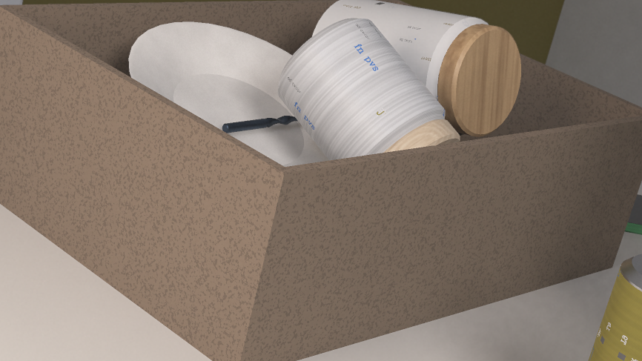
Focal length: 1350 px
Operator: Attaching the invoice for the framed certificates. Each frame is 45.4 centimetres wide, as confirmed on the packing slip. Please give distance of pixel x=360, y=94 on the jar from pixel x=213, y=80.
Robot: 14.1 centimetres
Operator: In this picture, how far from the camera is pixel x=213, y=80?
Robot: 88.2 centimetres
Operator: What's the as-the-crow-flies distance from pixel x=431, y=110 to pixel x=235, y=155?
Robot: 13.9 centimetres
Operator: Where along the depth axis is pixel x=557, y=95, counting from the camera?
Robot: 100.1 centimetres
